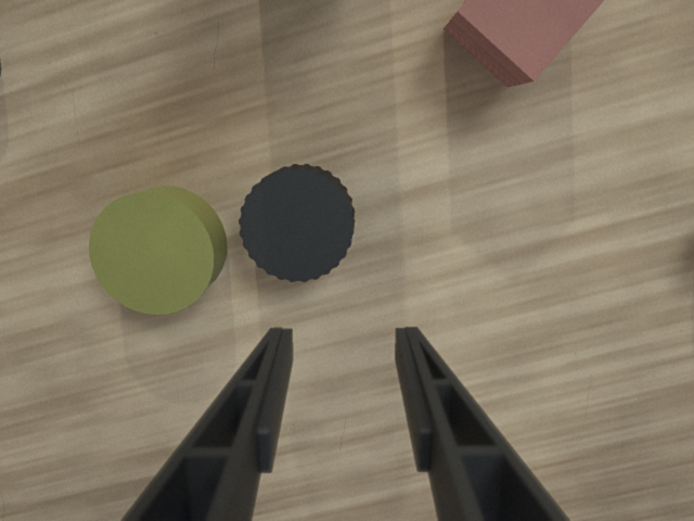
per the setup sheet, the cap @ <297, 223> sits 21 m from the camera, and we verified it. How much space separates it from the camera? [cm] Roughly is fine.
I think there's been a mix-up: it looks like 21 cm, not 21 m.
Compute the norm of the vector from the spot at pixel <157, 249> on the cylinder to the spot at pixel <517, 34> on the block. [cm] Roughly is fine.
16 cm.
